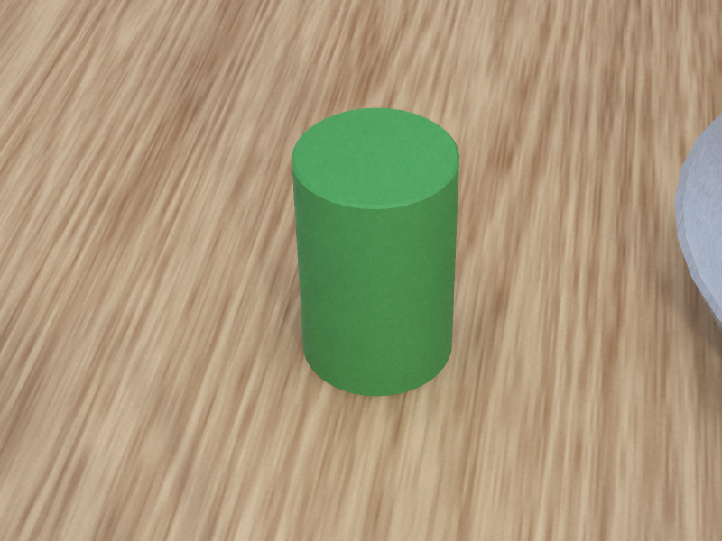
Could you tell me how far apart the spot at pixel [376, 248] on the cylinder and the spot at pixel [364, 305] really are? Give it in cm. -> Around 2.6 cm, point to point.
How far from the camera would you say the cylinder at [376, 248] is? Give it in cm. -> 44.4 cm from the camera.
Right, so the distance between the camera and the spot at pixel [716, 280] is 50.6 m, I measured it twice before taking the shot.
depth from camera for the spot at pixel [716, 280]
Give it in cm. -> About 50.6 cm, going by the photo. Is 50.6 m a typo?
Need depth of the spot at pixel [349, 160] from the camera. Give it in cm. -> That's 45.1 cm.
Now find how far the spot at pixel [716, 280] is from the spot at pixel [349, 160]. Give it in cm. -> It's about 15.1 cm.
